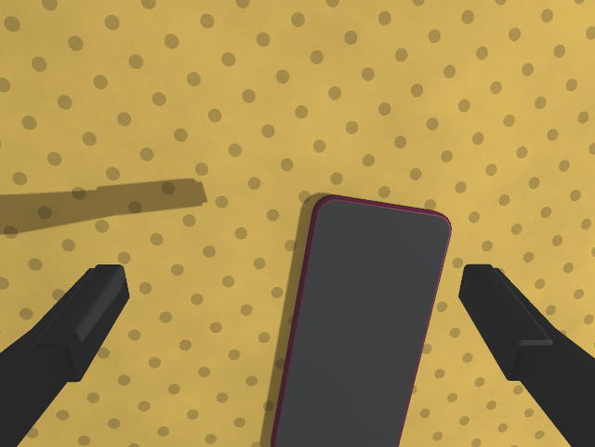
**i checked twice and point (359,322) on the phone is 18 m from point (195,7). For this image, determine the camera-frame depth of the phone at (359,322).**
About 23.1 cm

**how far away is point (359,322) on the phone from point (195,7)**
About 17.5 cm, going by the photo. Is 18 m a typo?

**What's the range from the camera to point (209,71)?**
About 20.3 cm

